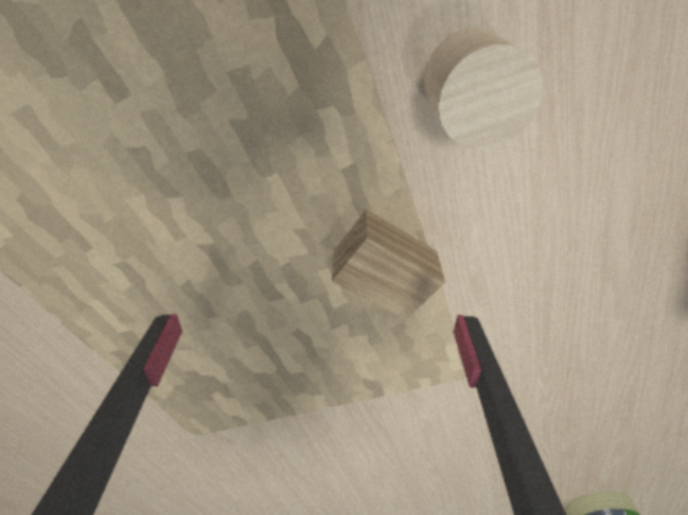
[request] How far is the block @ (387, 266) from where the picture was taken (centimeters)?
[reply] I'd estimate 19 centimeters.
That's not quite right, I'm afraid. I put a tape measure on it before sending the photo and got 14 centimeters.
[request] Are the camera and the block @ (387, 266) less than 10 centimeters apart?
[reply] no
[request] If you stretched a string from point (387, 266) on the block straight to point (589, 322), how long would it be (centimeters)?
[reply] Straight line: 11 centimeters.
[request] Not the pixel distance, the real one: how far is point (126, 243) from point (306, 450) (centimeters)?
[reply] It comes to 18 centimeters.
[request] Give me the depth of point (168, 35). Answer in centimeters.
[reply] 12 centimeters from the camera.
